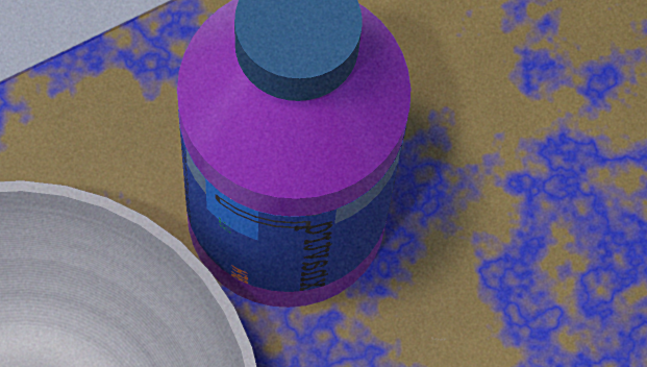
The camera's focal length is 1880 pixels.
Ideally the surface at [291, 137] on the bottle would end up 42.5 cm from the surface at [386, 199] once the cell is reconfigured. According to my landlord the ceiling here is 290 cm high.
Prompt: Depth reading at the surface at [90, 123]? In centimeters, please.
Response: Roughly 57 cm from the viewpoint.

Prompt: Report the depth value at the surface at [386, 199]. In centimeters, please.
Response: Its depth is about 51 cm.

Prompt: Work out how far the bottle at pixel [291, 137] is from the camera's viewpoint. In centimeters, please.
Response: The bottle at pixel [291, 137] sits about 45.6 cm away.

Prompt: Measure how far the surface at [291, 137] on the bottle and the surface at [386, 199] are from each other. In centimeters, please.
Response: 6.2 cm

